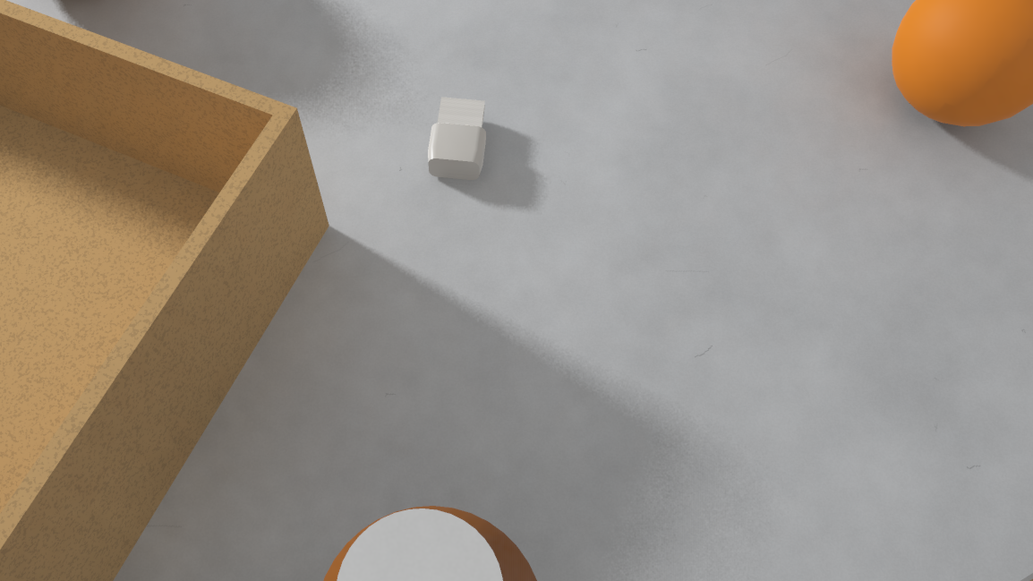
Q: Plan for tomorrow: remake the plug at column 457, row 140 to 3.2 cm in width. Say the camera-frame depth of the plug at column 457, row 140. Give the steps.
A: Actual size ≈ 2.4 cm
Opposite edges: (431, 136), (485, 141)
Size in pixels = √((485 - 431)² + (141 - 136)²) = 54 px
Focal length ≈ 800 px
Depth = focal length × actual size / size in pixels = 800 × 2.4 / 54 = 35.6 cm
